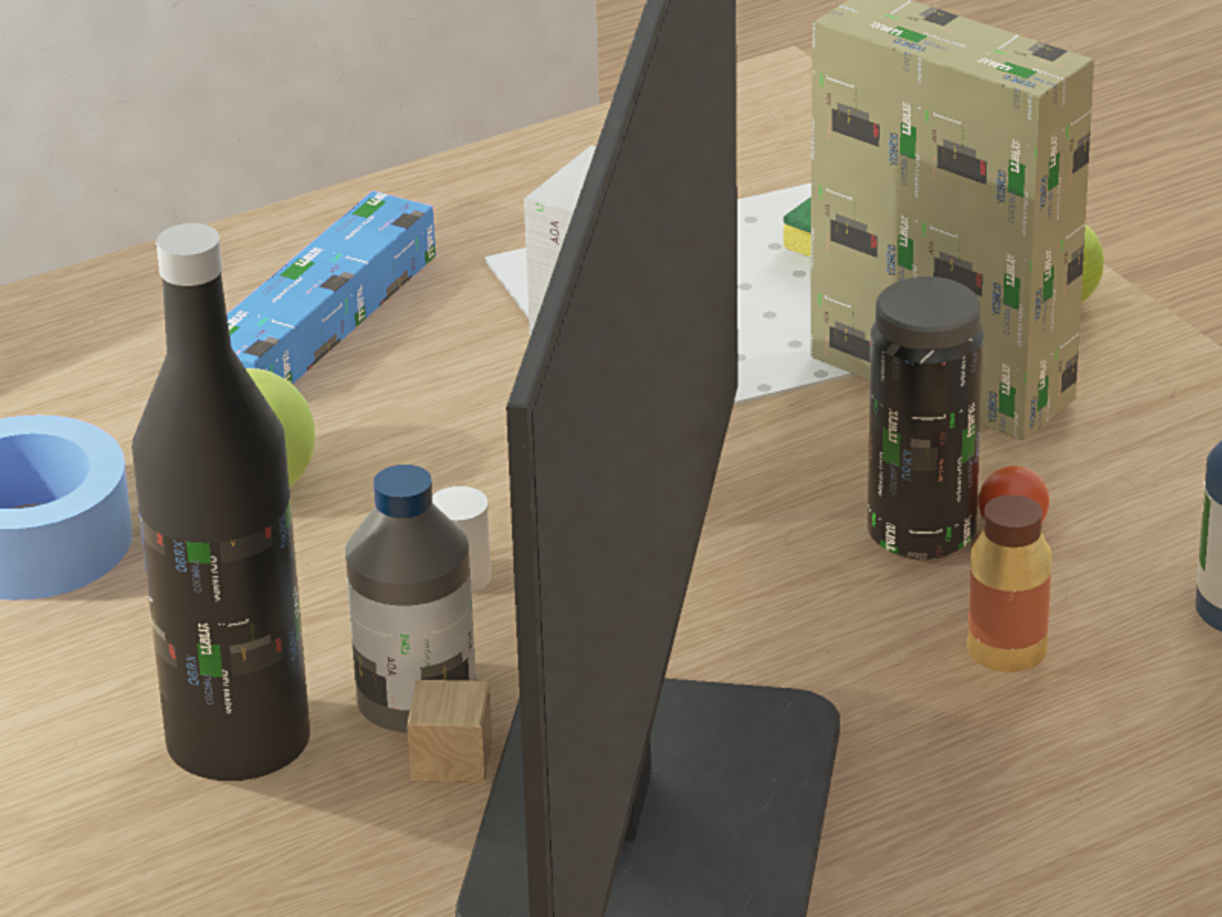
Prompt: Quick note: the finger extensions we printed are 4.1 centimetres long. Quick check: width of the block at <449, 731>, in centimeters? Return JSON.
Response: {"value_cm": 4}

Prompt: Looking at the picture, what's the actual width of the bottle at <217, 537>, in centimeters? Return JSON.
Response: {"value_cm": 7}

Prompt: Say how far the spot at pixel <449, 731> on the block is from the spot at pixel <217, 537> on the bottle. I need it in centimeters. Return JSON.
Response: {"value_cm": 16}

